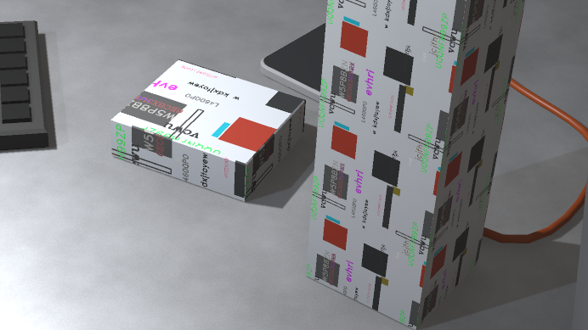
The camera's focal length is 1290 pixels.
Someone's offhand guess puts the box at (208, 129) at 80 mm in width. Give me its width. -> Around 97 mm, I'd say.
